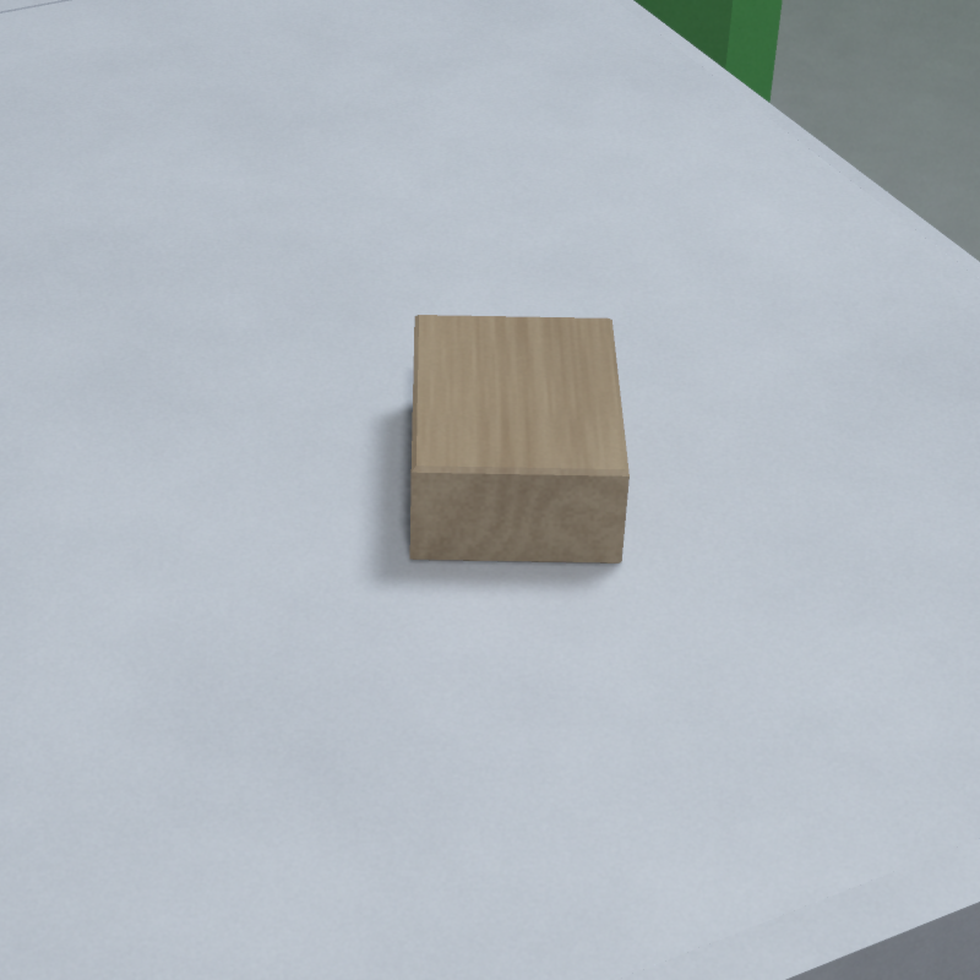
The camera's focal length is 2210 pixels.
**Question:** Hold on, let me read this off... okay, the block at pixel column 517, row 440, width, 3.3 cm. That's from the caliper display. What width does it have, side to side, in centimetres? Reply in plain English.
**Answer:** 3.3 cm, as you mentioned.

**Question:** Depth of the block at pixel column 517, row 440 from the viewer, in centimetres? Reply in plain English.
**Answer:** It's 34.2 cm away.

